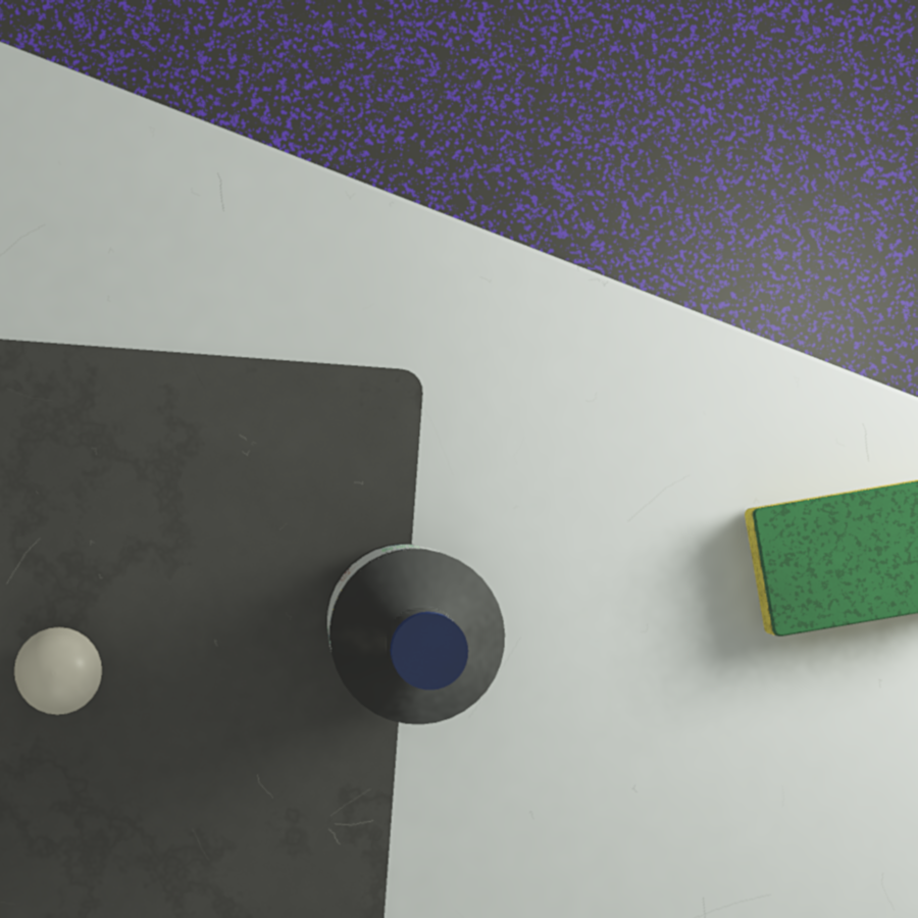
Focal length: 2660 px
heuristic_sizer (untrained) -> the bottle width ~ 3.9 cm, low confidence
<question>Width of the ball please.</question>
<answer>~4.2 cm</answer>
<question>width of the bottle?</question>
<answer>~7.5 cm</answer>
